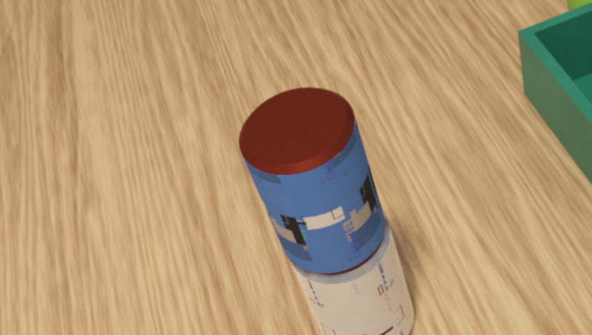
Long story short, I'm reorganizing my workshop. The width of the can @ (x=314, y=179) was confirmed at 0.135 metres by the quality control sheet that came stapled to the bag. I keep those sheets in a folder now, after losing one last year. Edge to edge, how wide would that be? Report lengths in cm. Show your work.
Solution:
True size = 13.5 cm, as given
So the width is 13.5 cm.
